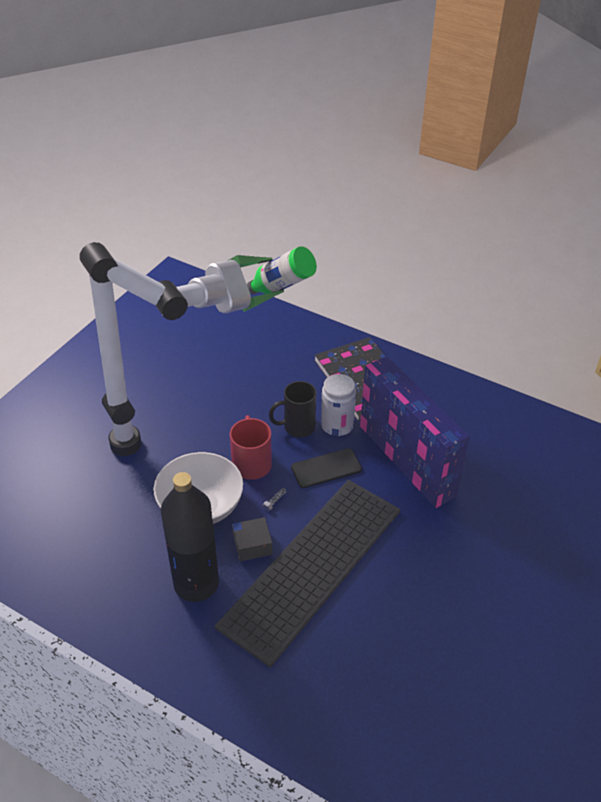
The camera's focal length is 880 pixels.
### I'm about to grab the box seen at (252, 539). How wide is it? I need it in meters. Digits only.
0.07

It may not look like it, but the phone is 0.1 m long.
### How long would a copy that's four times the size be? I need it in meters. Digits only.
0.4

